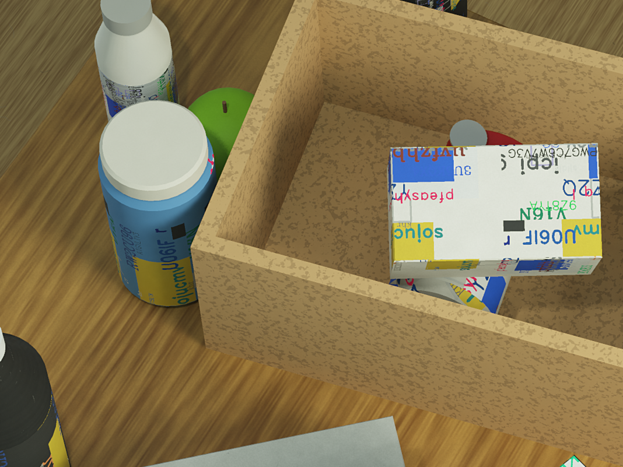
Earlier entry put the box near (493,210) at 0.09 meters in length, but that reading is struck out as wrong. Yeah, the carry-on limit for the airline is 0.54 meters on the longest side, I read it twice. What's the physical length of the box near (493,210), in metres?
Around 0.12 meters long.
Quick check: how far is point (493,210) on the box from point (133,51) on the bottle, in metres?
I'd say 0.25 meters.
